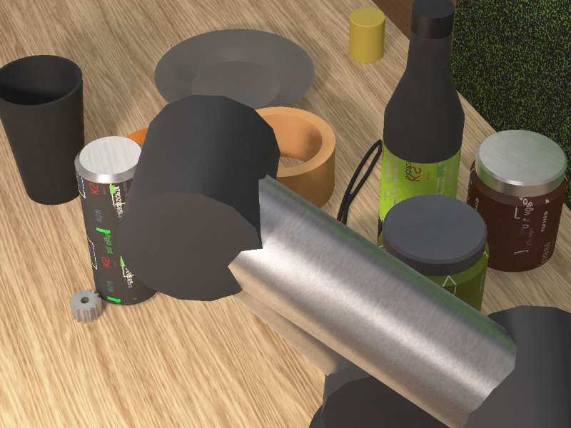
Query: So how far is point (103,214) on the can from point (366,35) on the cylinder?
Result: That's roughly 40.5 cm.
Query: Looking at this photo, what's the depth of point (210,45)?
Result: 116.6 cm from the camera.
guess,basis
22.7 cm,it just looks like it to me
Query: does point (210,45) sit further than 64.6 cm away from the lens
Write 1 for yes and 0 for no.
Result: 1
